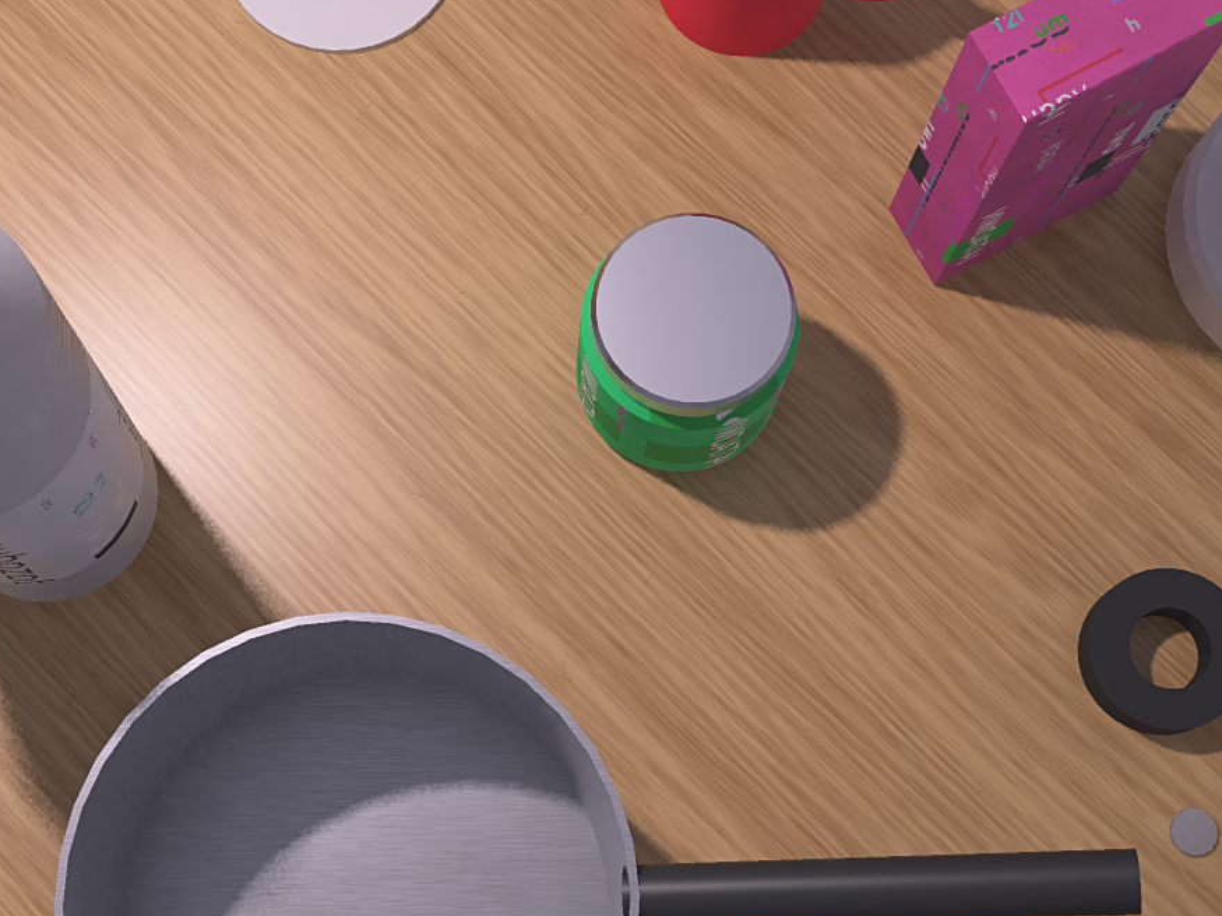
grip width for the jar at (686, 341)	81 millimetres.
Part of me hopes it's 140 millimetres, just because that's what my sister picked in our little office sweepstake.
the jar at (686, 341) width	81 millimetres.
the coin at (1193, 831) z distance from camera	918 millimetres.
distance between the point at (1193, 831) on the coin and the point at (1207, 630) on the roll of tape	79 millimetres.
